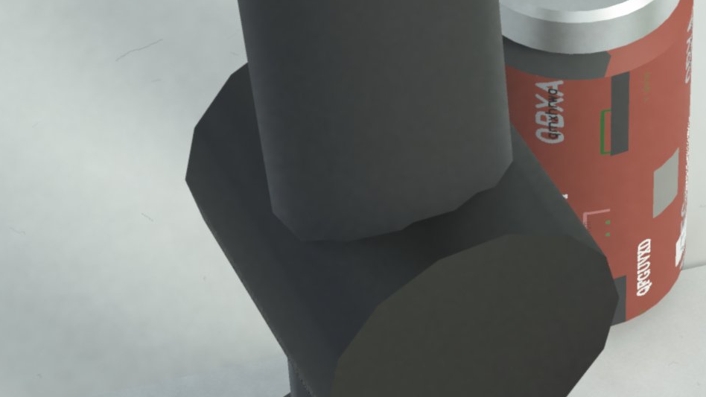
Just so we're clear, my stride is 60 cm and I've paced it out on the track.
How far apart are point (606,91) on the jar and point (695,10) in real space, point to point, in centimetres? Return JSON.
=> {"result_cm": 17}
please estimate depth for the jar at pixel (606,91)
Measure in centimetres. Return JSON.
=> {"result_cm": 89.8}
